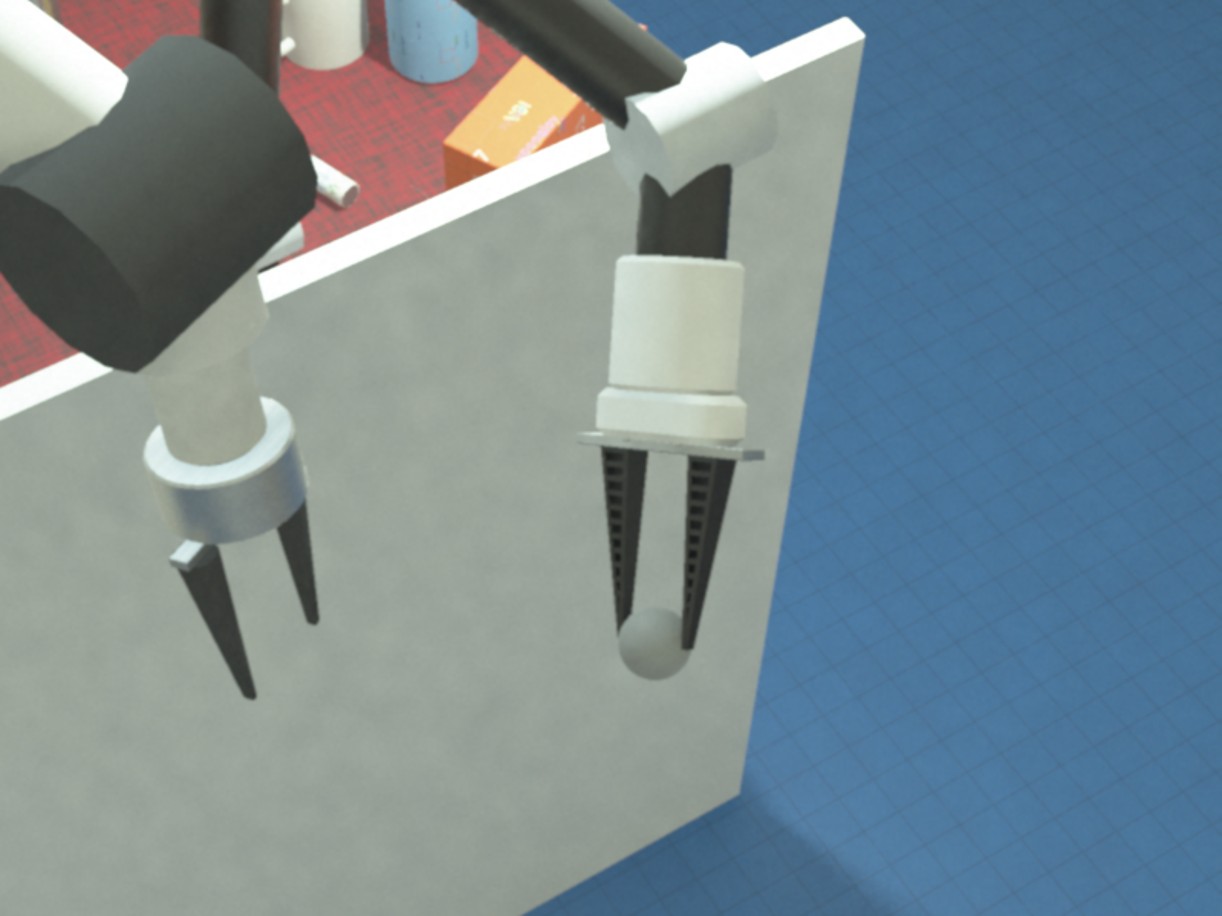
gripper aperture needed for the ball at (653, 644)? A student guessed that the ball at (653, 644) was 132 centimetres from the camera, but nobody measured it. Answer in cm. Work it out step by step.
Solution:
Depth ≈ 106.9 cm
Edges: (619, 653), (681, 636)
Size in pixels = √((681 − 619)² + (653 − 636)²) = 64 px
Focal length ≈ 2010 px
Actual size = depth × size in pixels / focal length = 106.9 × 64 / 2010 = 3.4 cm
